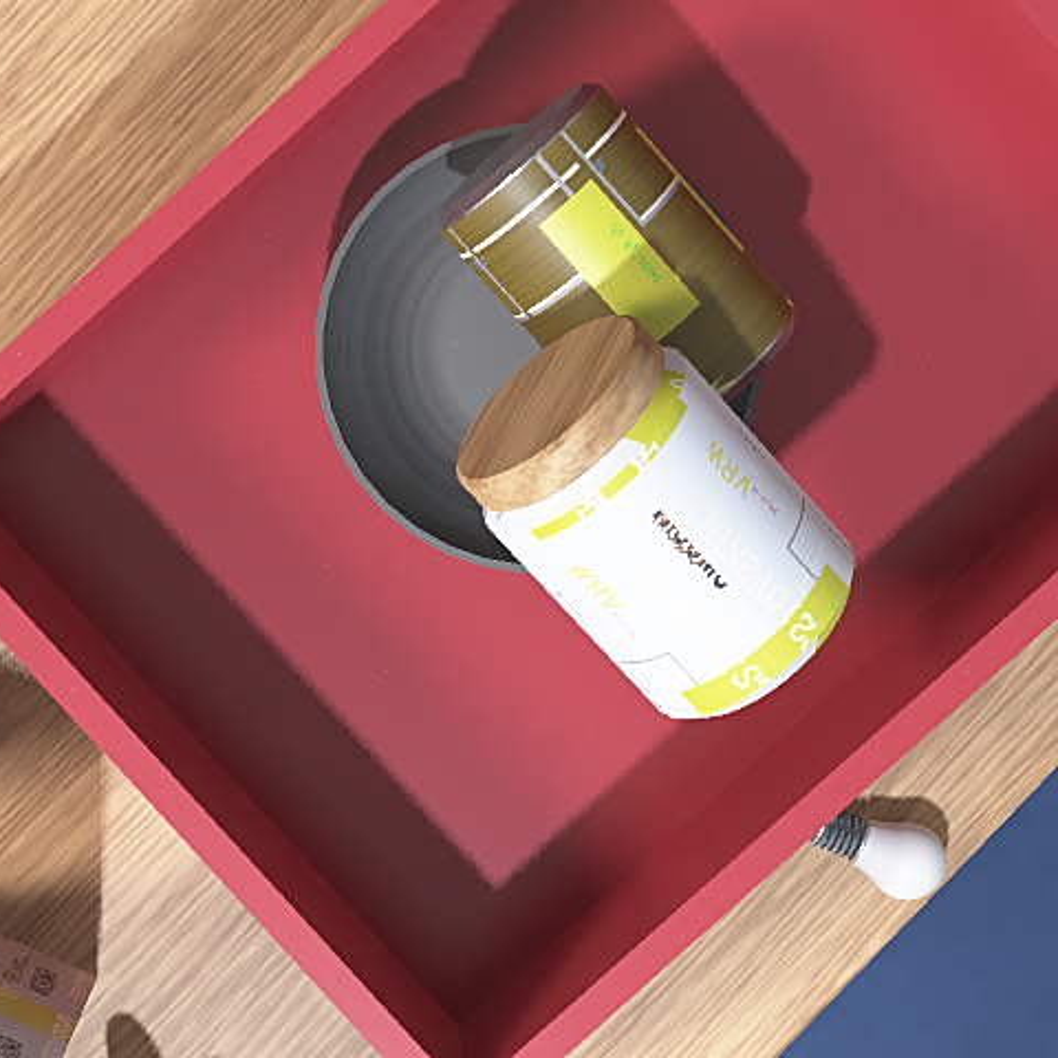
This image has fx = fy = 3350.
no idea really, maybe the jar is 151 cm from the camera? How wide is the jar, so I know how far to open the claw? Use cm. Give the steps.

Distance from the camera ≈ 108.0 cm
Edge pixels: (563, 607), (750, 433)
Apparent size = sqrt((750 - 563)^2 + (607 - 433)^2) = 255 px
Actual size = distance from the camera * apparent size / focal length = 108.0 * 255 / 3350 = 8.2 cm
